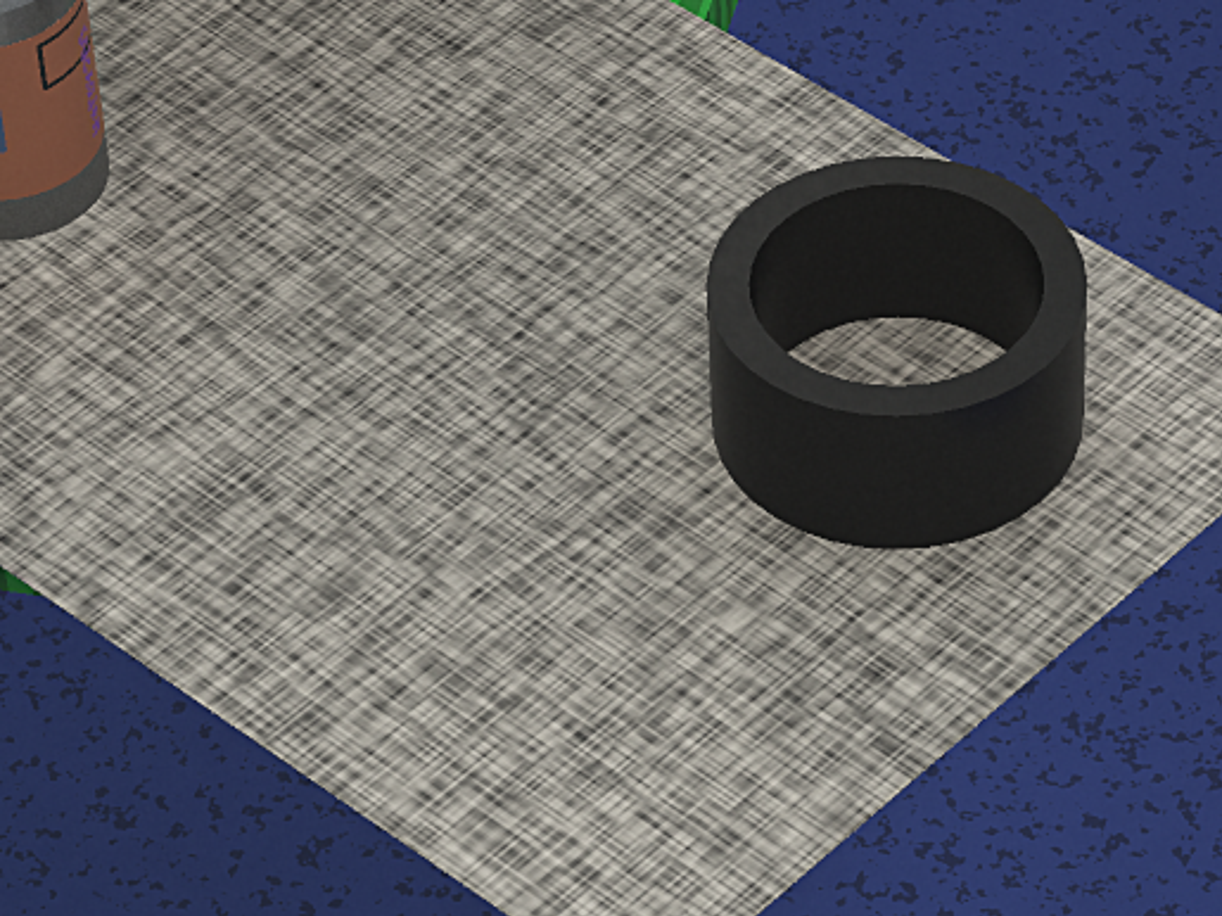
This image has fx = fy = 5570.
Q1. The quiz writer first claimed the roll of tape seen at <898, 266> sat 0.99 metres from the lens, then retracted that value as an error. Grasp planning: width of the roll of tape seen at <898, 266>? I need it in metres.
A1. Roughly 0.1 metres

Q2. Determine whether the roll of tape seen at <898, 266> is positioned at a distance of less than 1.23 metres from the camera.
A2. No

